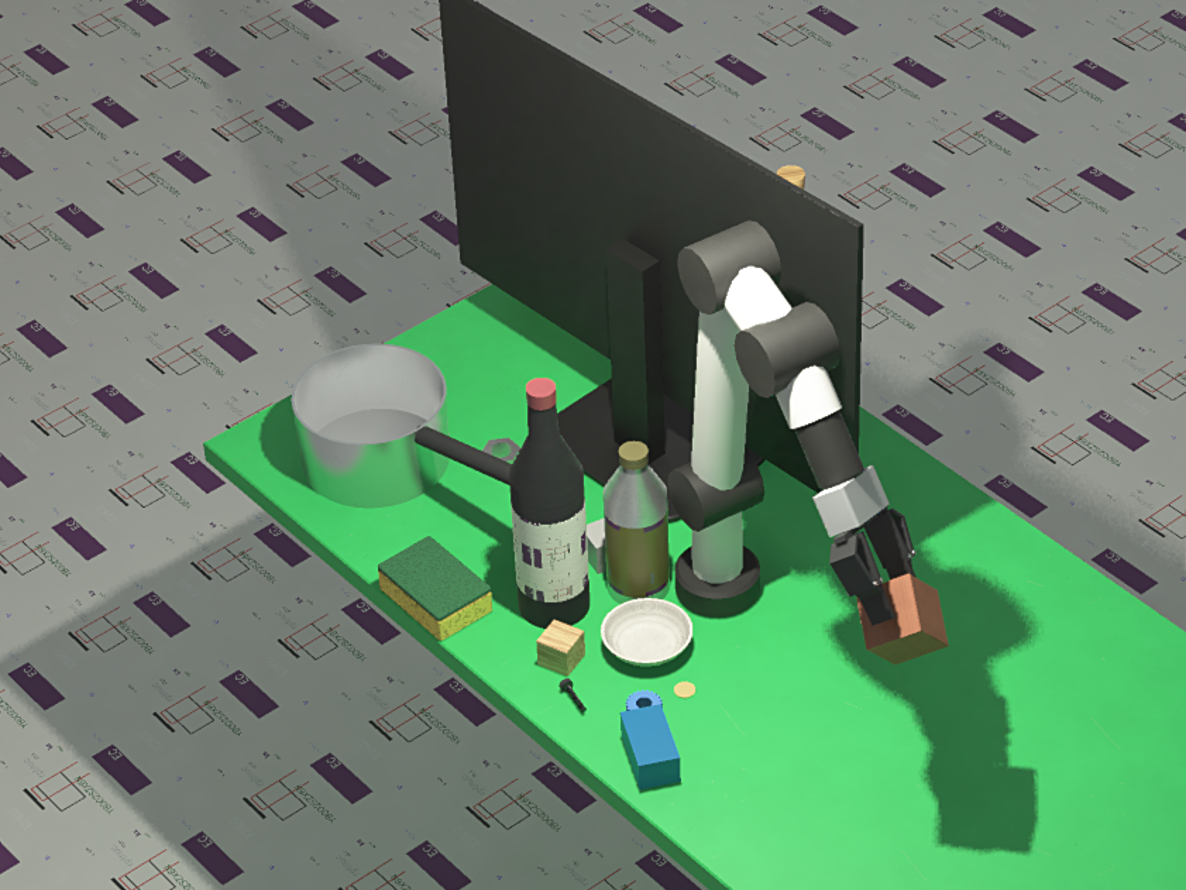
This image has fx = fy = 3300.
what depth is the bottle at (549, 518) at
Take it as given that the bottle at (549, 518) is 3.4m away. 3.4m
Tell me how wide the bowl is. 0.09m
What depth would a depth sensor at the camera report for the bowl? 3.49m
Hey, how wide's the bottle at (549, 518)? 0.08m
